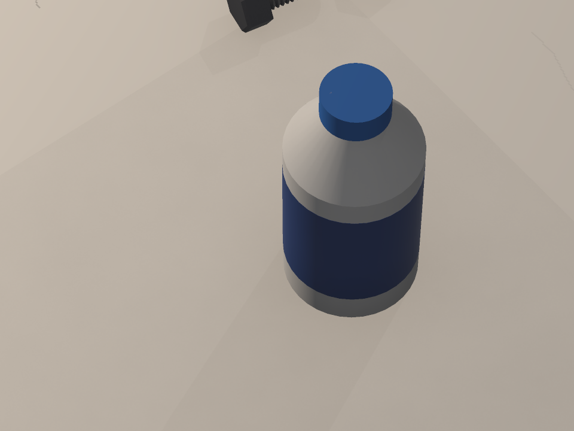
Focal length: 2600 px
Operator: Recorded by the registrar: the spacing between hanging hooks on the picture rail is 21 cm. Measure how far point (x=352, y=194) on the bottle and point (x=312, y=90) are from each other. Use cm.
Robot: approx. 15.2 cm
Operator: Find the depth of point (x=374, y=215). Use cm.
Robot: approx. 107.7 cm
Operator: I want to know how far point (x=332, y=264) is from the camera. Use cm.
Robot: approx. 110.9 cm
